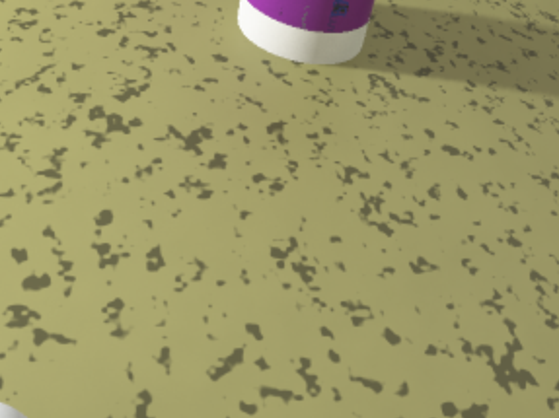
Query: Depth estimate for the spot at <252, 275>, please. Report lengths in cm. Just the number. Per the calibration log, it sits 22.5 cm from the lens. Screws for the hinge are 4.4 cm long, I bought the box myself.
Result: 22.5
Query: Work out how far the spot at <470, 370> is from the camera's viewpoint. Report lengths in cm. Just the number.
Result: 21.8
